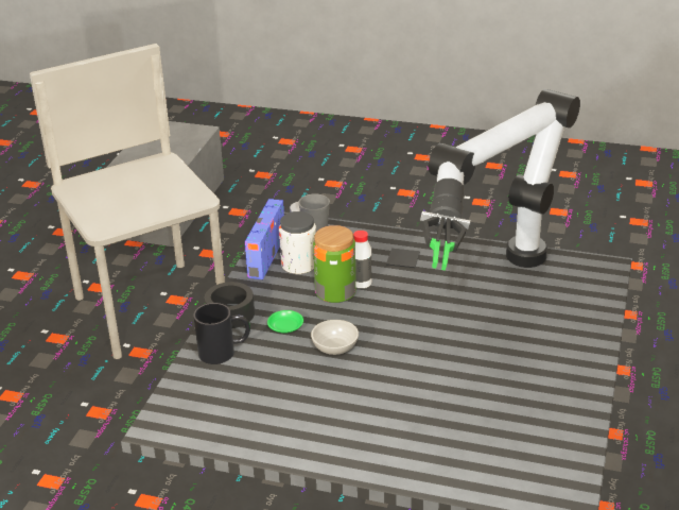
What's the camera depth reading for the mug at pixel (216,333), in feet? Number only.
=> 7.2
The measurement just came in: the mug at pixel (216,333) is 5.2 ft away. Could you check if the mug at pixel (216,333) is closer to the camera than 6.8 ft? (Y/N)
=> Y
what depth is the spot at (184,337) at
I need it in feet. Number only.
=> 8.8
